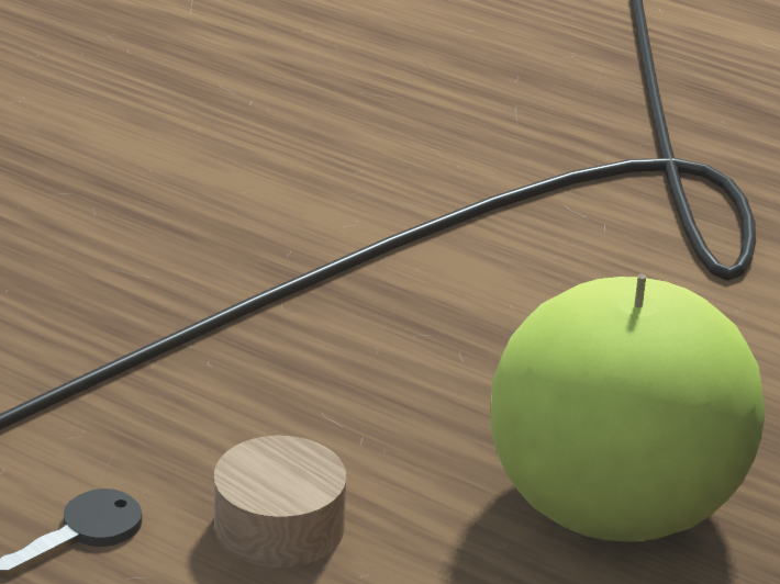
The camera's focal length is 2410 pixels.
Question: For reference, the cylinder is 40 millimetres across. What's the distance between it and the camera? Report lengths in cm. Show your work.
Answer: Real span ~ 4.0 cm (your figure)
Edges: (214, 501), (345, 501)
Span in pixels = 345 - 214 = 131 px
Depth = focal length * real span / span in pixels = 2410 * 4.0 / 131 = 73.6 cm
